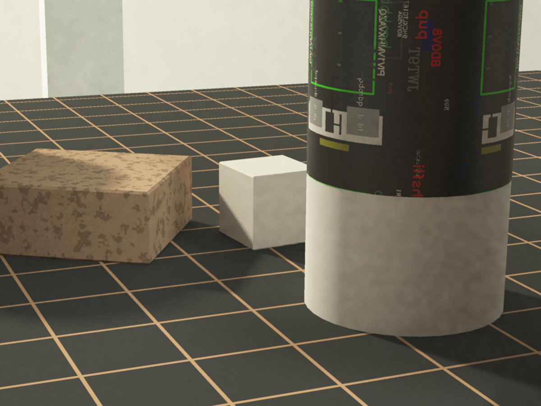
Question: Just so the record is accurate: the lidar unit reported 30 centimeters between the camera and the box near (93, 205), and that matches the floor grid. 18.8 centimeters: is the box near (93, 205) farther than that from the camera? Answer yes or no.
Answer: yes

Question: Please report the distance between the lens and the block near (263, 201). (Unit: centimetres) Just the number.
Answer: 31.3

